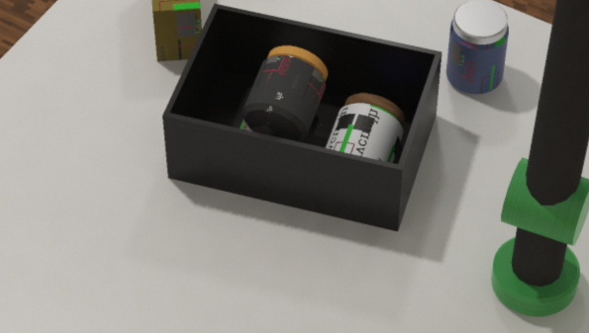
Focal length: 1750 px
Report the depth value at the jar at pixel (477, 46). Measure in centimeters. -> 223 cm
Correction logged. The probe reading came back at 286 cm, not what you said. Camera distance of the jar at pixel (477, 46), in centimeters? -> 286 cm
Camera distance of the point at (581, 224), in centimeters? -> 255 cm
